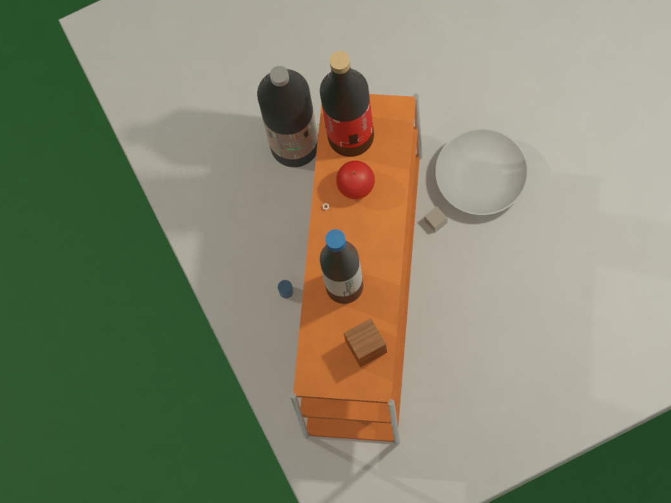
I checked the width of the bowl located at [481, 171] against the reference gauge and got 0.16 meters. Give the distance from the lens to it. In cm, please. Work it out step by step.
Physical size ~ 16.0 cm, as given
Edges: (435, 171), (528, 171)
Apparent size = 528 - 435 = 93 px
Focal length ~ 2020 px
Depth = focal length * physical size / apparent size = 2020 * 16.0 / 93 = 347.5 cm
